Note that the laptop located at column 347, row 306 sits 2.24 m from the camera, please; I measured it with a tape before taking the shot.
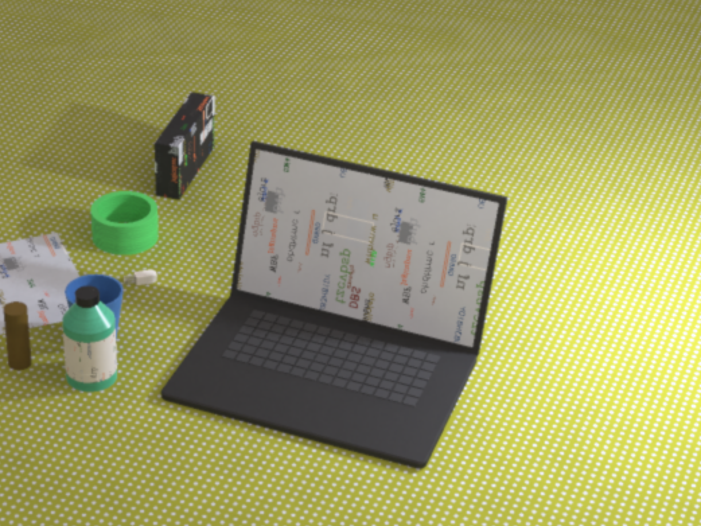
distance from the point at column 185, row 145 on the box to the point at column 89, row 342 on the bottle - 0.49 m
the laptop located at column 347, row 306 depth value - 2.24 m
